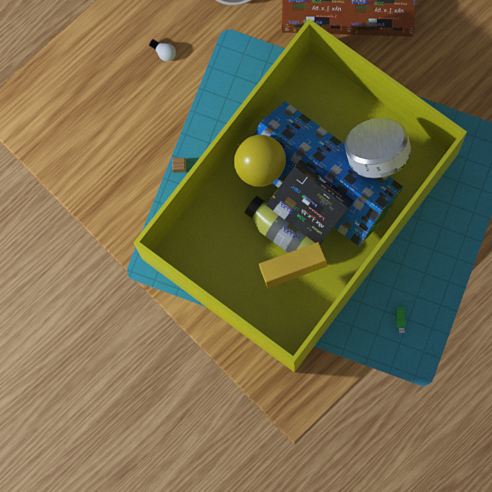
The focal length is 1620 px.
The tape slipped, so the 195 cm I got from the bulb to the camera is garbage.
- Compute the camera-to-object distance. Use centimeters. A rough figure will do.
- approx. 225 cm
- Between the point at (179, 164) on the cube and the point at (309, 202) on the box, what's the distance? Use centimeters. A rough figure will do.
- approx. 21 cm
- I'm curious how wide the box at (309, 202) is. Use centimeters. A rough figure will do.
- approx. 9 cm
